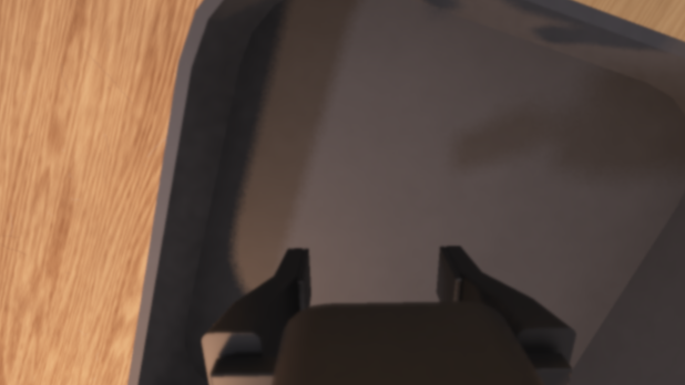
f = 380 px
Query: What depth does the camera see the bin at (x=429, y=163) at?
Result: 22.4 centimetres.
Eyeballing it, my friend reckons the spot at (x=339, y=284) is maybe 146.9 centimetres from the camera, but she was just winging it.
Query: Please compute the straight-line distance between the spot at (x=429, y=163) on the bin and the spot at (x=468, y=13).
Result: 8 centimetres.
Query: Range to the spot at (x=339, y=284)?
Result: 25.2 centimetres.
